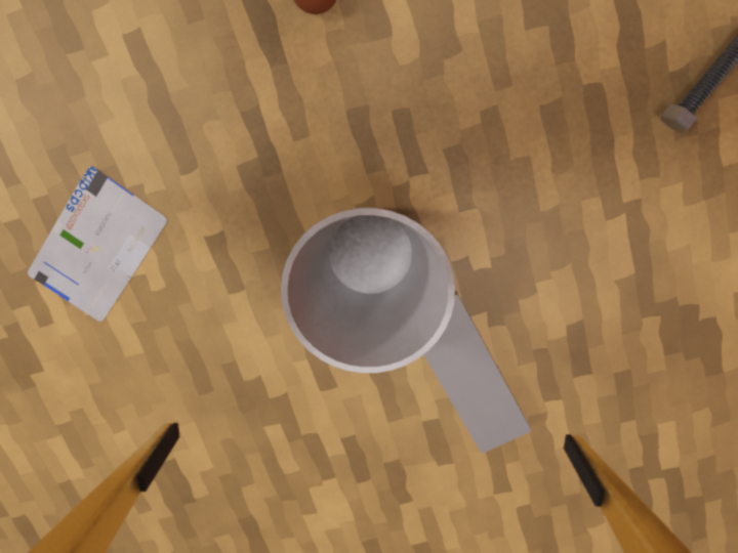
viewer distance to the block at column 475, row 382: 30 centimetres
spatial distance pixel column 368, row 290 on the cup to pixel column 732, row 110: 23 centimetres
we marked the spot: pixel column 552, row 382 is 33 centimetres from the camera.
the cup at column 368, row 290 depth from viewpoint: 31 centimetres
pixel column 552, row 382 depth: 33 centimetres
